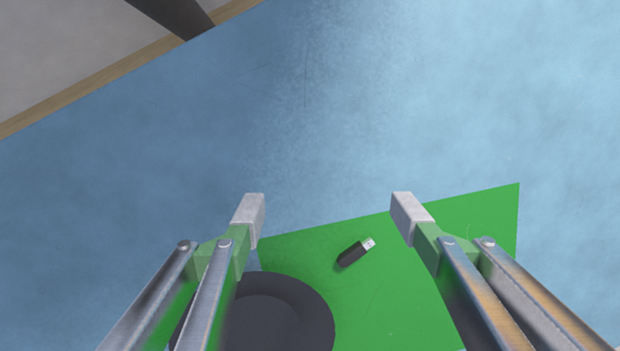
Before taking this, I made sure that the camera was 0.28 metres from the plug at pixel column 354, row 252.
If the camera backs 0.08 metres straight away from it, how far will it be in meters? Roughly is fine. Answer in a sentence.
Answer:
That comes to 0.36 metres.
